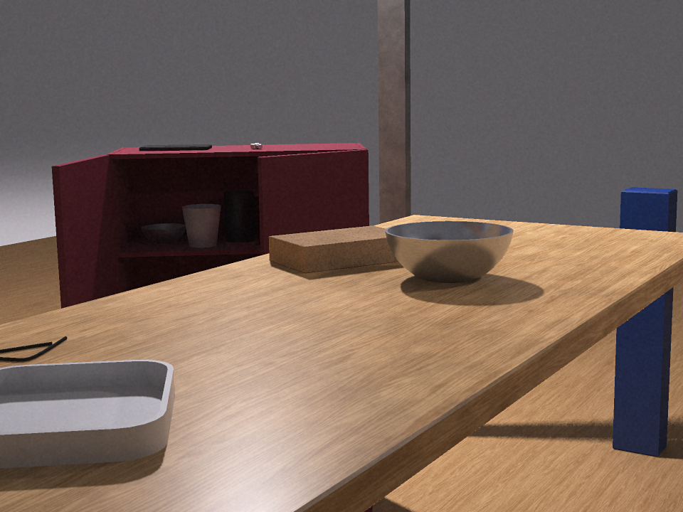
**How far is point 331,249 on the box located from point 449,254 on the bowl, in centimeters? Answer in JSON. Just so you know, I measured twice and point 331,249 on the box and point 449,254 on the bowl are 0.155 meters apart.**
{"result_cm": 15.5}

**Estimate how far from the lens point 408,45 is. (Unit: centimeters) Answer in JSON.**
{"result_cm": 228.4}

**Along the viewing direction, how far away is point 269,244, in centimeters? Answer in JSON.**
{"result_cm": 110.9}

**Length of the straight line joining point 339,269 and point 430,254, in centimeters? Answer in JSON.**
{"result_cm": 14.2}

